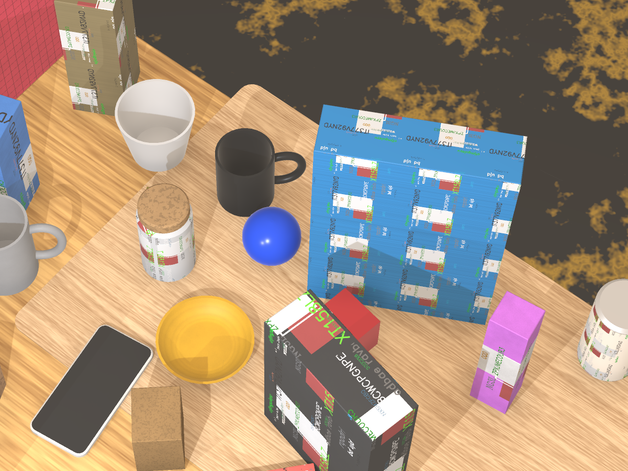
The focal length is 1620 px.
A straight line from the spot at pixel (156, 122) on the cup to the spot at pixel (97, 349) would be 30 centimeters long.
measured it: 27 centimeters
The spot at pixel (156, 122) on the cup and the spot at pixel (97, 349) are 27 centimeters apart.
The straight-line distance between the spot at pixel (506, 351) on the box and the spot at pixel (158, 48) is 115 centimeters.
